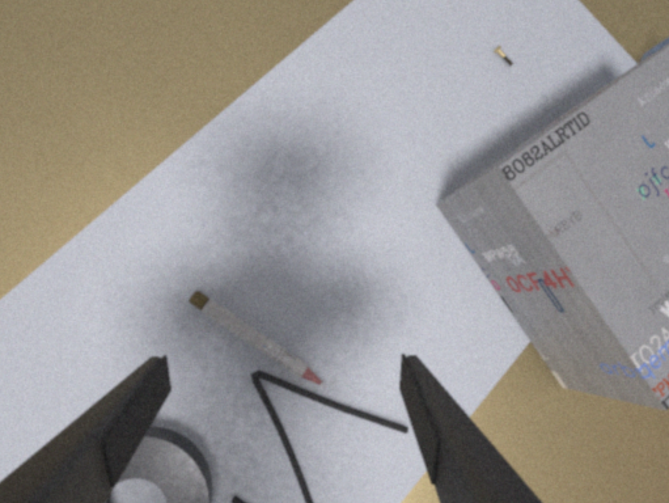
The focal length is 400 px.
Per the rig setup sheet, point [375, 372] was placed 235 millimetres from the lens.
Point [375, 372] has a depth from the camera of 235 millimetres.
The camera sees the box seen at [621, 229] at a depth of 204 millimetres.
